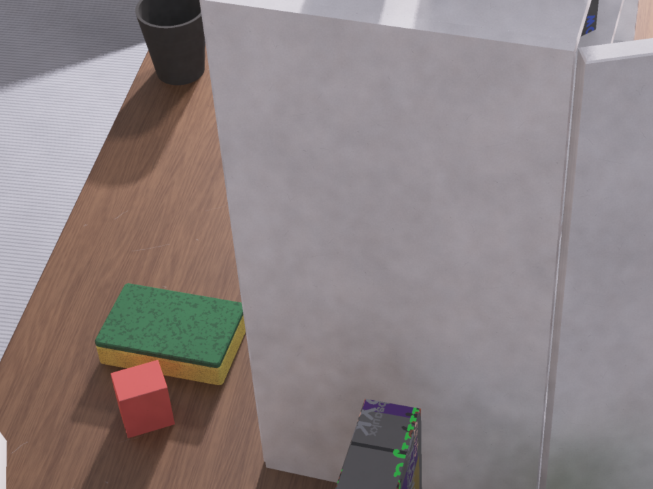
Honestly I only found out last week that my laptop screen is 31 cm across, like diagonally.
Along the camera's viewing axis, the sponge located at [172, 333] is 112.3 cm out.
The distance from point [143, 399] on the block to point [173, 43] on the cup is 43.3 cm.
